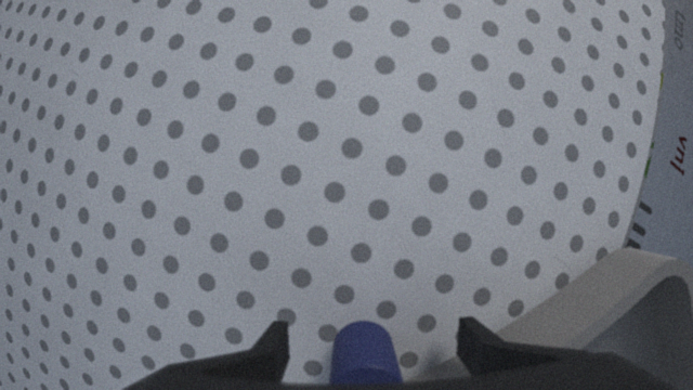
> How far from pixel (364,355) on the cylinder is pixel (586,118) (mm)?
137
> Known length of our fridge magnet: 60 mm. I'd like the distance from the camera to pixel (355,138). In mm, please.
134
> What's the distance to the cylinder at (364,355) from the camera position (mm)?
103
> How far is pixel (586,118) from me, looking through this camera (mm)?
132
